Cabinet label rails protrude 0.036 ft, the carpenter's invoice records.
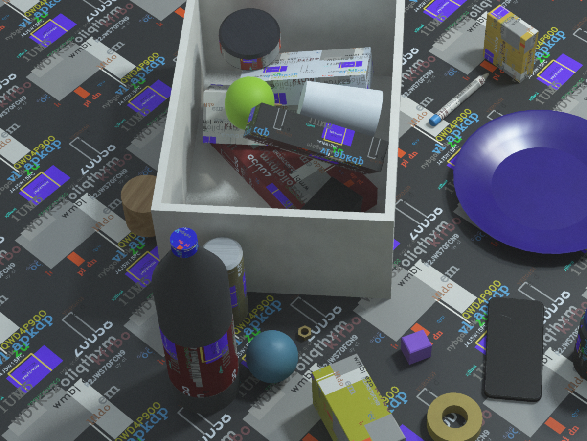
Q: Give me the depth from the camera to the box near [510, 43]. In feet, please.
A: 7 ft.
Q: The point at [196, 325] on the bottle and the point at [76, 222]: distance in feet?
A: 1.4 ft.
